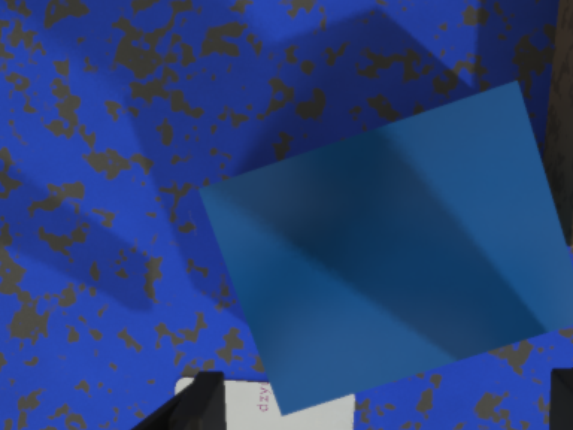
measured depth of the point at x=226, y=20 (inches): 5.9
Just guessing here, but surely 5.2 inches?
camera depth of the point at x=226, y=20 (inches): 5.9
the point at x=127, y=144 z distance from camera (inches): 6.2
